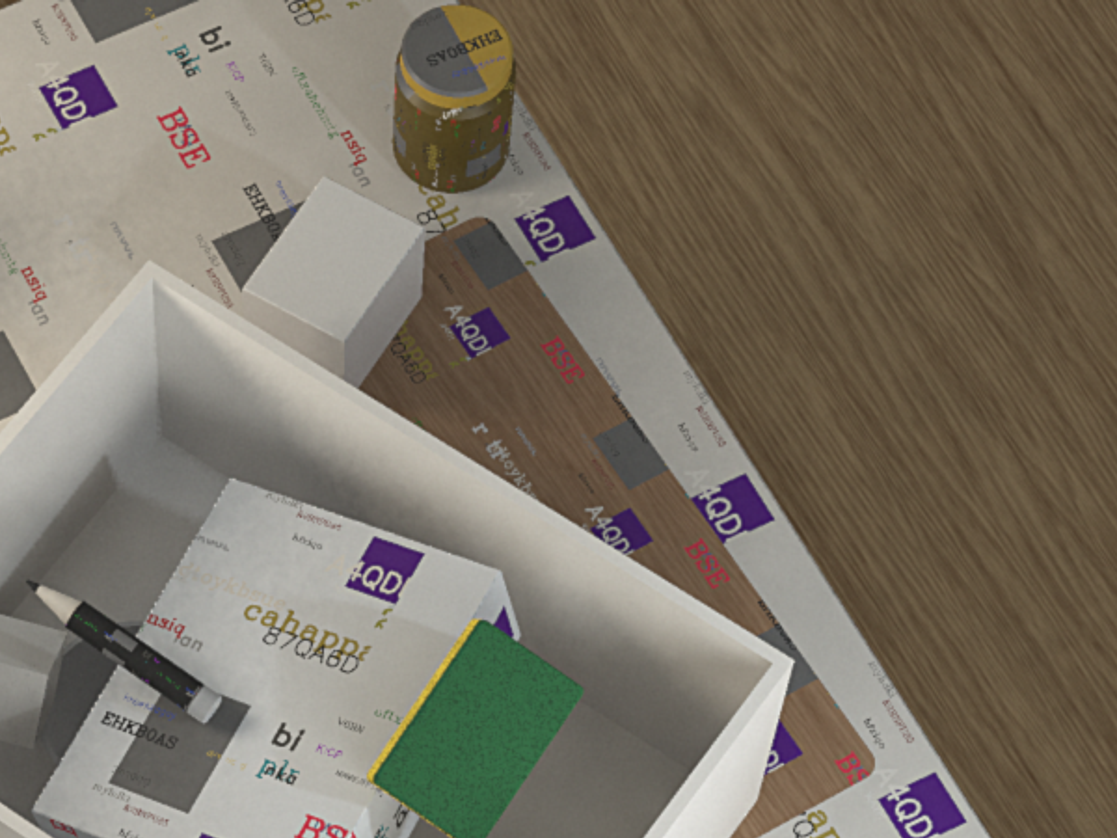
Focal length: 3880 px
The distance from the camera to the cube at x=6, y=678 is 6.6 feet.
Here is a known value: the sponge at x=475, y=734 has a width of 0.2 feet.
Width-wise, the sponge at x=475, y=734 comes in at 0.2 feet.
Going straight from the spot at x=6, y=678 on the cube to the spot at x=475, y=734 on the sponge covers 0.8 feet.
